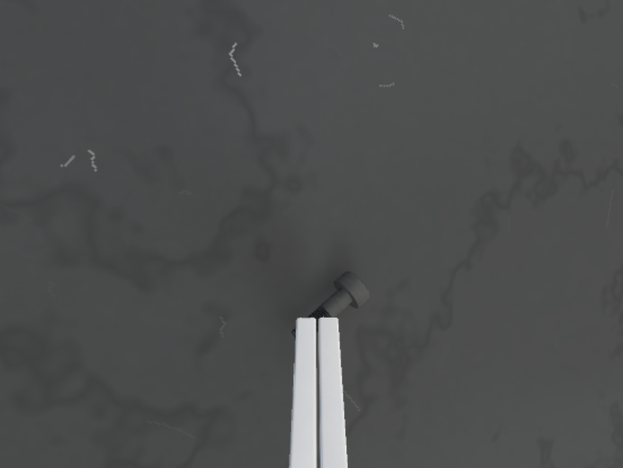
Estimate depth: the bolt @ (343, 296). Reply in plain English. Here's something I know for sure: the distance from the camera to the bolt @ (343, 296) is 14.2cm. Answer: Relative to the camera, the bolt @ (343, 296) sits at a depth of 14.2cm.
